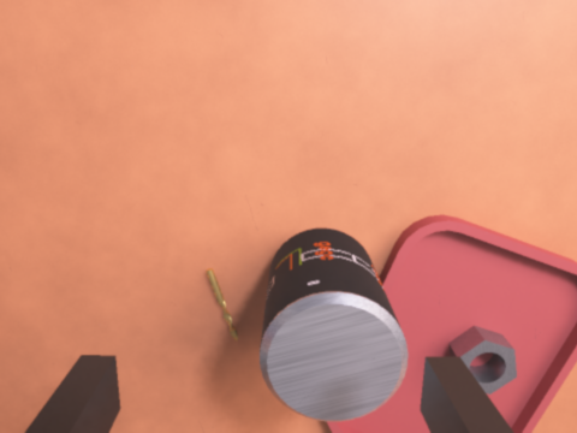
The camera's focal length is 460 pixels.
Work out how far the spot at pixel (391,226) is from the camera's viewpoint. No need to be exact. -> 32 cm
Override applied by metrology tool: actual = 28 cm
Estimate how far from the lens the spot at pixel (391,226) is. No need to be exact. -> 28 cm
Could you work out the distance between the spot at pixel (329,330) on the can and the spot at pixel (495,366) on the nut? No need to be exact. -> 16 cm
